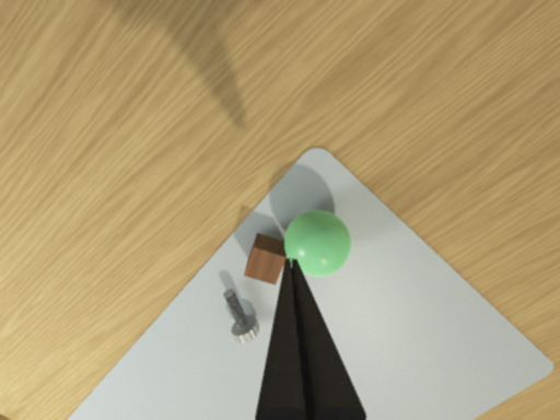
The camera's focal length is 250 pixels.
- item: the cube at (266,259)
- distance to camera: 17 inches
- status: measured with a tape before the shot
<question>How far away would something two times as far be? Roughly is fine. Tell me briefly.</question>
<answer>Going by the figure you gave, it's 34 inches.</answer>
